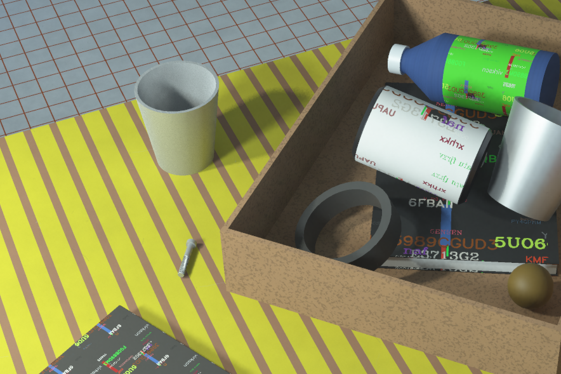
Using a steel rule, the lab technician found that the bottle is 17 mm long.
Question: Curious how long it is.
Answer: I think there's been a mix-up: it looks like 17 cm, not 17 mm.

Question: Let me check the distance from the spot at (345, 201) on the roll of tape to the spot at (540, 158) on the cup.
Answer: About 18.5 cm

